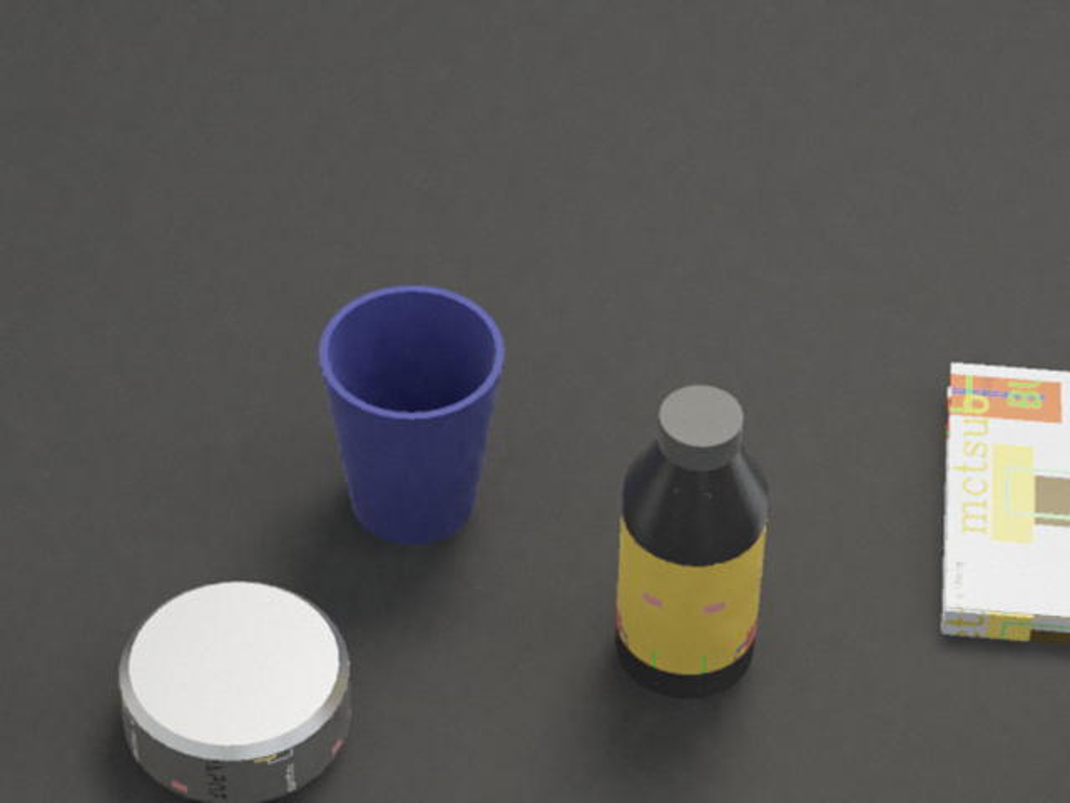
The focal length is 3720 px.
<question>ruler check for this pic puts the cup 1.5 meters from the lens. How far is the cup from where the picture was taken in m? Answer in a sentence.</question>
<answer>The depth is 1.5 meters.</answer>
